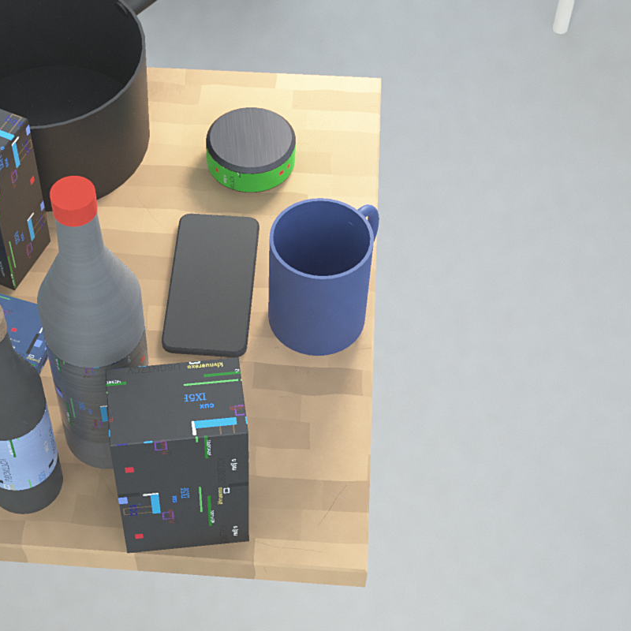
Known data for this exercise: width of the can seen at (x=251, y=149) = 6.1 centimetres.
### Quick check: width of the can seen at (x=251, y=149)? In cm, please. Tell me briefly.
6.1 centimetres

